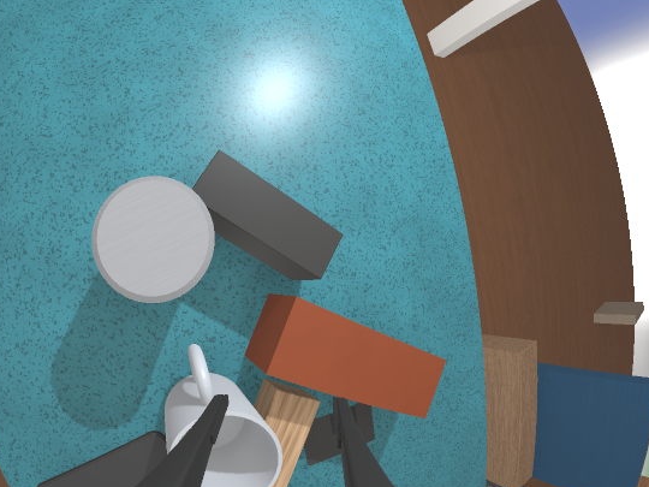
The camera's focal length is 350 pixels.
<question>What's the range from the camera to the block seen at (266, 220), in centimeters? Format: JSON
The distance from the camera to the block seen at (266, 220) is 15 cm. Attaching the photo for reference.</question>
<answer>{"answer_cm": 15}</answer>
